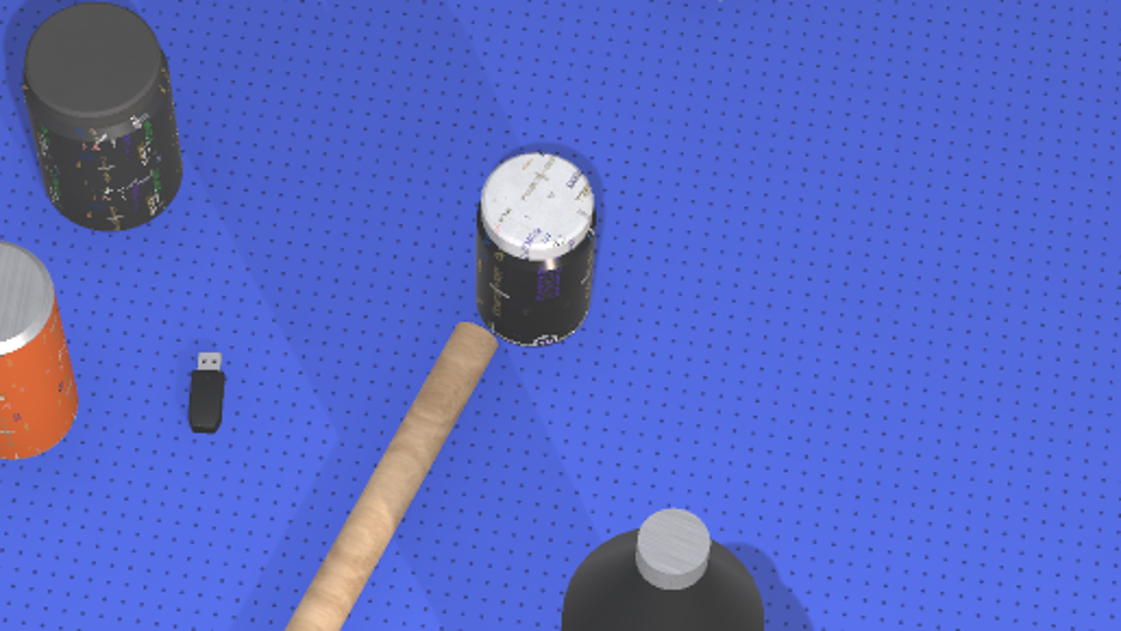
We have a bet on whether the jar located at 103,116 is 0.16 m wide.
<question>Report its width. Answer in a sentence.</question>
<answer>In reality, the jar located at 103,116 is 0.07 m wide.</answer>
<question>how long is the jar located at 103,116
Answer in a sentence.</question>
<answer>Along its longest axis, the jar located at 103,116 measures 0.13 m.</answer>
